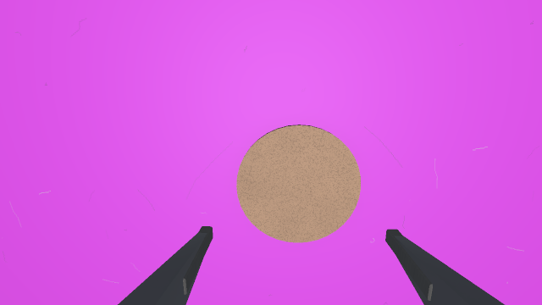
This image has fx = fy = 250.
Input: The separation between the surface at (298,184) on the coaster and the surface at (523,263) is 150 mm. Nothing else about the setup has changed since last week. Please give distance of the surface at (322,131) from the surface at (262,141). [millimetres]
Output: 34 mm
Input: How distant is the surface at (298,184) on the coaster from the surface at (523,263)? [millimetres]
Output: 150 mm
